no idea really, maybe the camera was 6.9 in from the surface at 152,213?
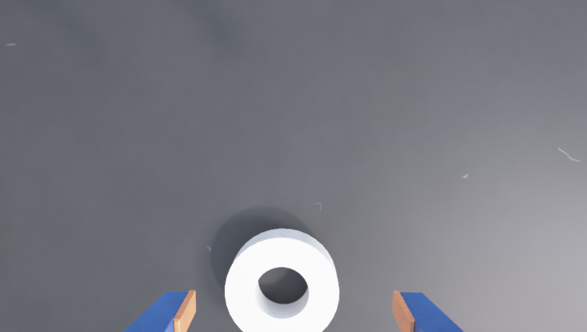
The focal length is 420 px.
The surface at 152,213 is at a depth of 10.2 in.
